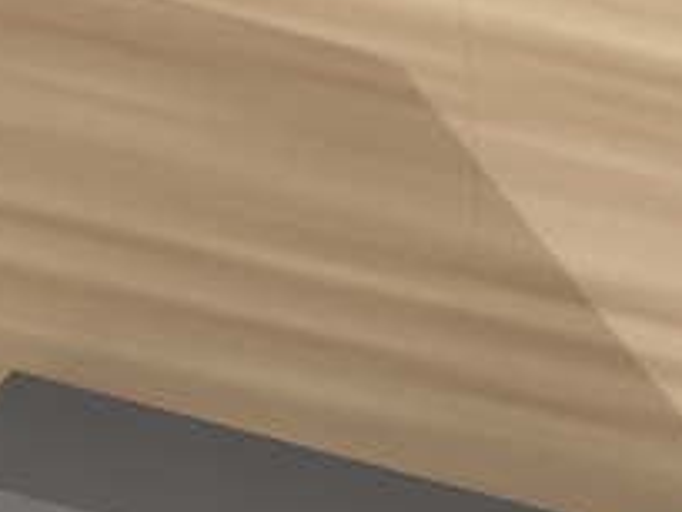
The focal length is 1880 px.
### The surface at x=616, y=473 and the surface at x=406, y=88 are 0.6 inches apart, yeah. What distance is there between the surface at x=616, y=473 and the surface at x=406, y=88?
0.6 inches

